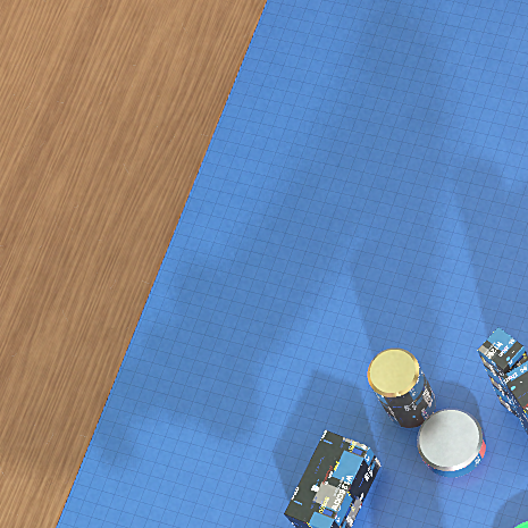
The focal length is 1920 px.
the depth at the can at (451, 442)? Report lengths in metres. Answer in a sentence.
I'd say 2.43 metres.
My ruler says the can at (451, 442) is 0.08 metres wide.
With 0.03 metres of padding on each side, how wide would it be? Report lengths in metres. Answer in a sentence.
It works out to 0.14 metres.
